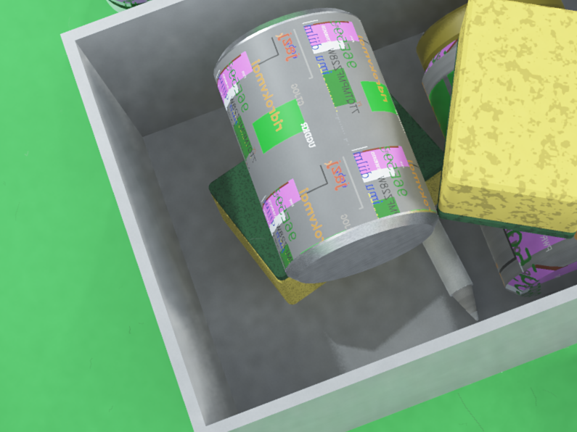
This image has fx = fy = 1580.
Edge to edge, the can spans 7.2 cm.
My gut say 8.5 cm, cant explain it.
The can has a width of 7.2 cm.
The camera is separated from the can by 69.4 cm.
